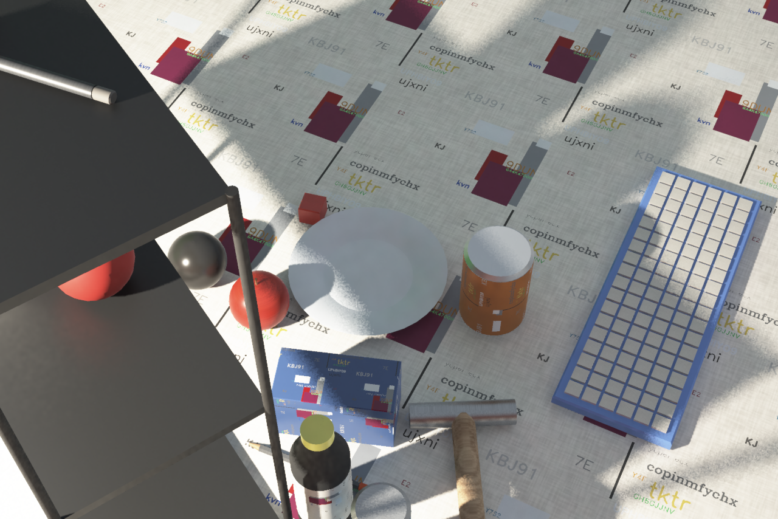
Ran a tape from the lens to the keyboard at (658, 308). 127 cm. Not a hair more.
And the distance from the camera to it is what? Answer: 127 cm.
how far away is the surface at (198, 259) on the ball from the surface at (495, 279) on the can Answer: 33 cm.
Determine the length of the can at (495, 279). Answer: 13 cm.
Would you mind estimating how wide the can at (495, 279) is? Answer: 7 cm.
